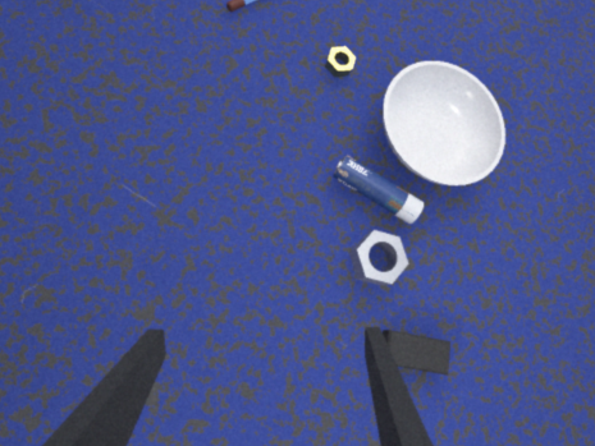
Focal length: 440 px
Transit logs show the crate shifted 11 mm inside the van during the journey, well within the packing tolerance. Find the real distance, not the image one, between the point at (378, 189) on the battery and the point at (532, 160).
153 mm

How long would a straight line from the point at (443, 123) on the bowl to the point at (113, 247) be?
254 mm

